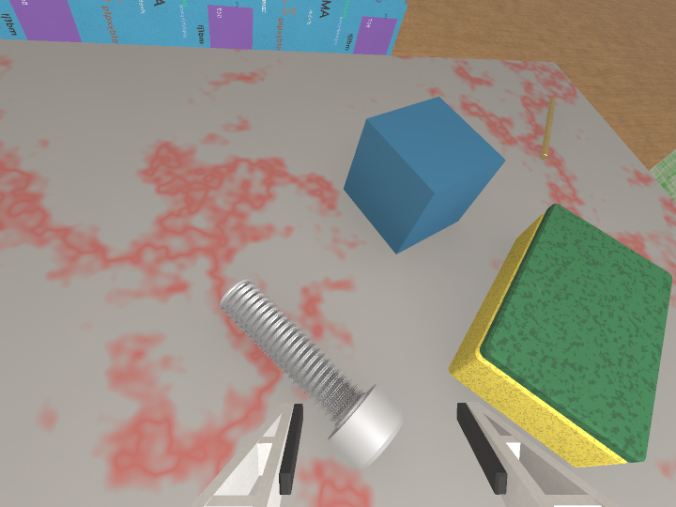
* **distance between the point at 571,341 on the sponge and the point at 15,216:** 8.9 inches
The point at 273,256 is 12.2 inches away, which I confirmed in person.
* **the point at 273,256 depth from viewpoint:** 12.2 inches
